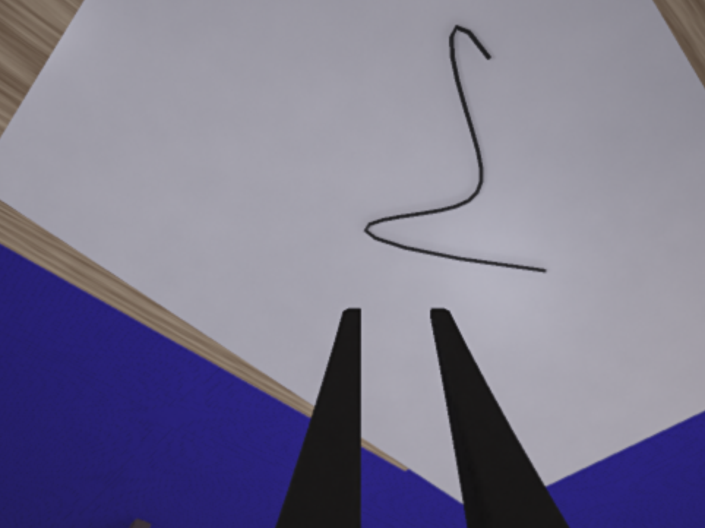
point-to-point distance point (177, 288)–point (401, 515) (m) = 1.75
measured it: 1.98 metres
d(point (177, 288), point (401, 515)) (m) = 1.98
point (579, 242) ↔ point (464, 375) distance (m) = 0.35
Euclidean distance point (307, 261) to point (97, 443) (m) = 1.84
